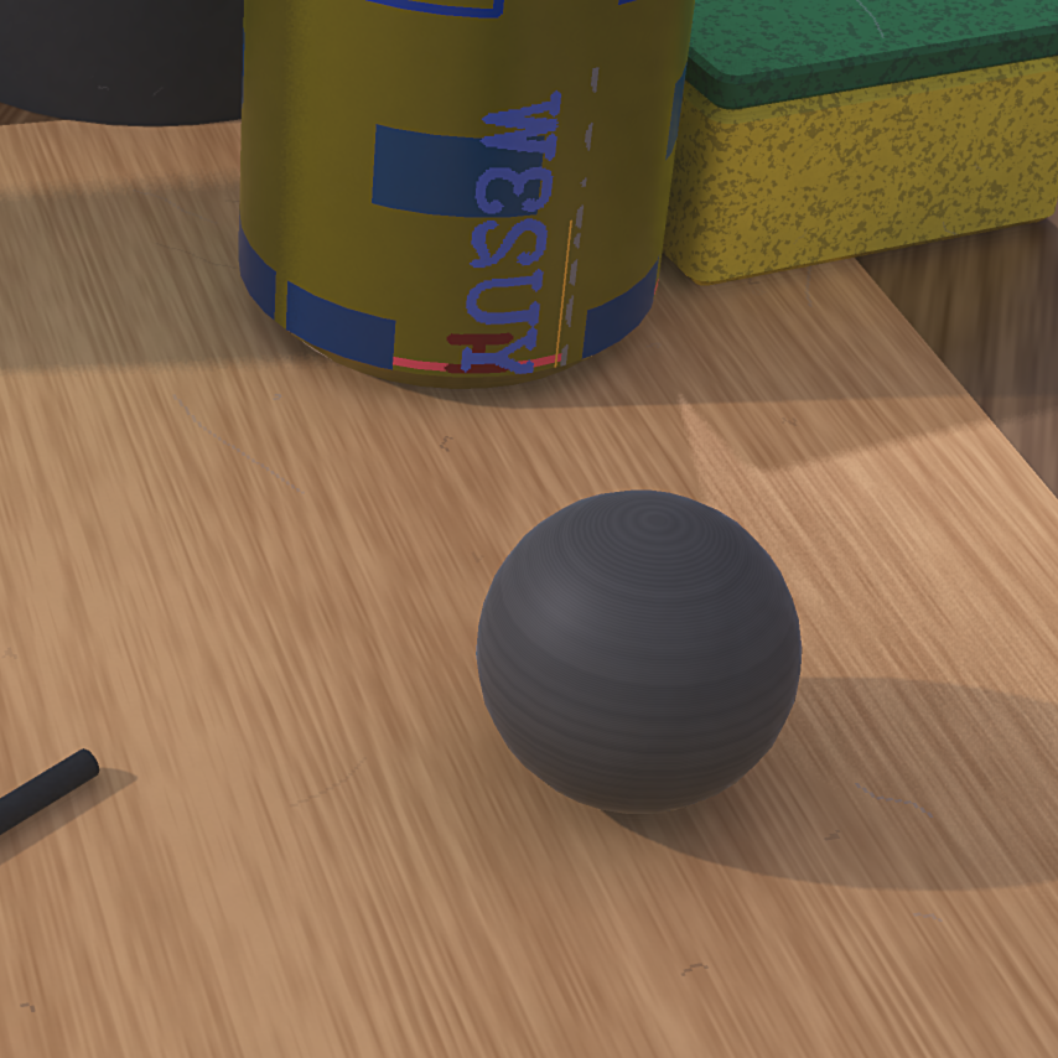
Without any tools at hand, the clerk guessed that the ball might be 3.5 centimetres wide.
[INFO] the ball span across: 3.9 centimetres.
